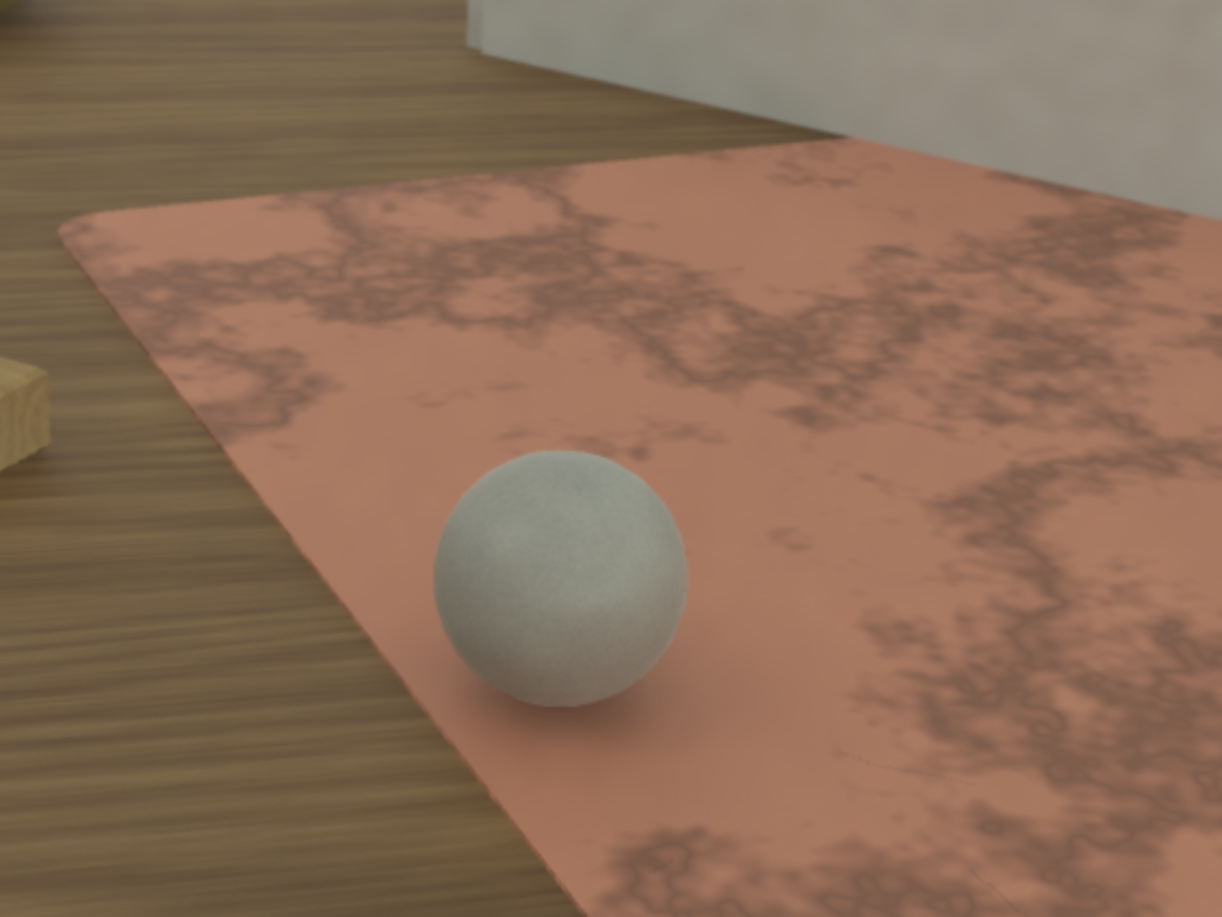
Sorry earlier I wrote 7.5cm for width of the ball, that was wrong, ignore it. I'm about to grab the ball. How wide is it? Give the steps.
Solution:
Depth ≈ 41.9 cm
Endpoints: (434, 578), (687, 578)
Span in the image = 687 - 434 = 253 px
Focal length ≈ 2550 px
Physical span = depth × span in the image / focal length = 41.9 × 253 / 2550 = 4.2 cm
